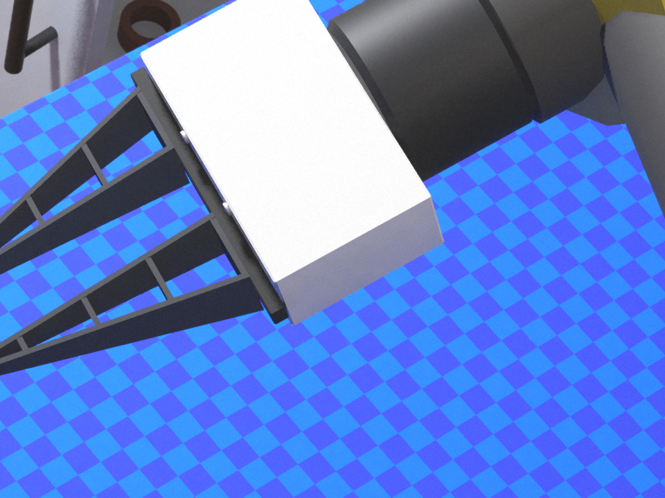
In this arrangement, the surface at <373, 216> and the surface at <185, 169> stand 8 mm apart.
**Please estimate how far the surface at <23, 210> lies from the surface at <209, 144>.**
about 7.5 centimetres

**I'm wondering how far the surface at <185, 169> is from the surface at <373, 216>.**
8 mm can't be right. It looks like about 8 centimetres.

